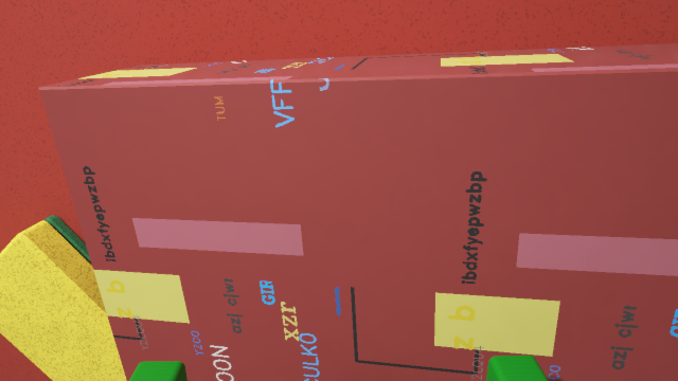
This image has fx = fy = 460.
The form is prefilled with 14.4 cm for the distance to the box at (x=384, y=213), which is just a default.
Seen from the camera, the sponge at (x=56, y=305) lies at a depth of 24 cm.
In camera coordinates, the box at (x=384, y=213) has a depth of 14.3 cm.
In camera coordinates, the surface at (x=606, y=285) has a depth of 13.7 cm.
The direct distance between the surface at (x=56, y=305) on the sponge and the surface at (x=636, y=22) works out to 29.1 cm.
